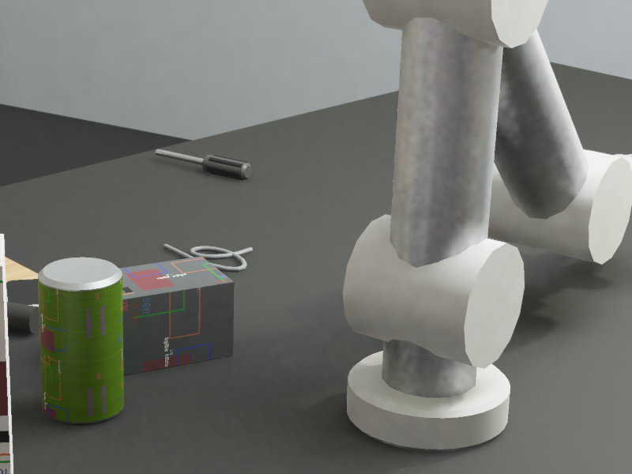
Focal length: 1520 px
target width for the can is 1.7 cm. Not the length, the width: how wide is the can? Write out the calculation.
Depth: about 120.2 cm
Edges: (40, 342), (123, 340)
Apparent size = sqrt((123 - 40)^2 + (342 - 340)^2) = 83 px
True size = depth * apparent size / focal length = 120.2 * 83 / 1520 = 6.6 cm
